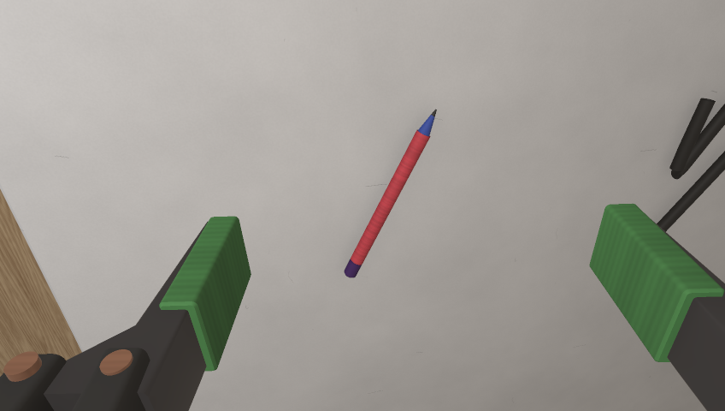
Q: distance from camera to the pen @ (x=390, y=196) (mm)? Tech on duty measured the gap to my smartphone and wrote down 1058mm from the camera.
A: Depth: 212mm.
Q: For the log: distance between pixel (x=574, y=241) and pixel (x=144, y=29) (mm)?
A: They're about 253mm apart.
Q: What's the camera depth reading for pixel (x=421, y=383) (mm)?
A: Roughly 305mm from the viewpoint.
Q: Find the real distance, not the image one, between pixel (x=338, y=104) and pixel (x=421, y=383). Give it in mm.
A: Approximately 210mm.
